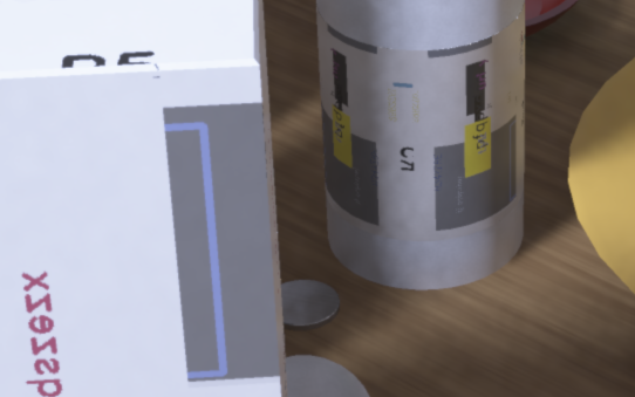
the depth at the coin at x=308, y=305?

578 mm

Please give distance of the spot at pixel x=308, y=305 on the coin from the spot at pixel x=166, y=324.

198 mm

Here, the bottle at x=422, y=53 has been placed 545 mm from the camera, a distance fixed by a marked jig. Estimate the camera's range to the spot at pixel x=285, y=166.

633 mm

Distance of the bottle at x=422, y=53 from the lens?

545 mm

